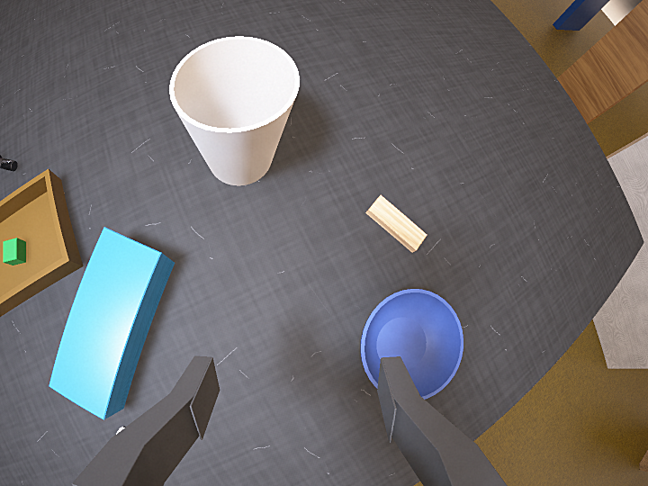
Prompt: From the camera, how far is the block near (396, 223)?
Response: Approximately 12 inches.

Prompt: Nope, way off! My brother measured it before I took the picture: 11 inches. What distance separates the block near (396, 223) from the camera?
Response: It's 11 inches away.

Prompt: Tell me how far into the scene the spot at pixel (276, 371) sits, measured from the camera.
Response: Depth: 9.6 inches.

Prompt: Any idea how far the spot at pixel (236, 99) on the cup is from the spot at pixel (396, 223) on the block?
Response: 6.6 inches

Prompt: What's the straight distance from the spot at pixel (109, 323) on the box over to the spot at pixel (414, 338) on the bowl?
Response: 9.2 inches

